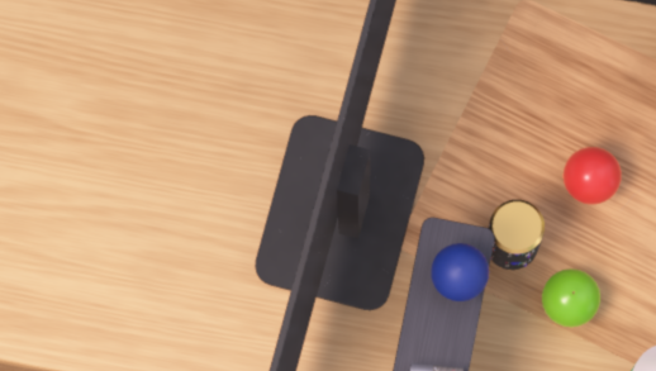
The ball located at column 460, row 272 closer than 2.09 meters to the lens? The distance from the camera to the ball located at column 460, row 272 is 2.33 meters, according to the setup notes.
nope
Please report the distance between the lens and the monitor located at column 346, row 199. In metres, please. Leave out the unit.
2.36
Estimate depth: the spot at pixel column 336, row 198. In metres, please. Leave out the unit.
2.37
